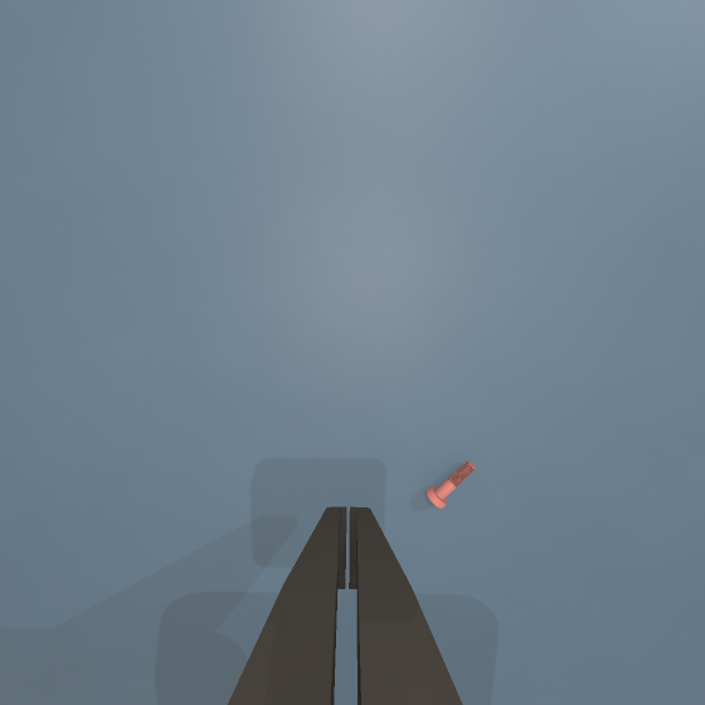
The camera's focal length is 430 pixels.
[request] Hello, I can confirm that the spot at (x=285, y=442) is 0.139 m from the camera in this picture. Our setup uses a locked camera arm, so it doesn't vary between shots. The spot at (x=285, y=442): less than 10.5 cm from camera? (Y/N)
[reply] N
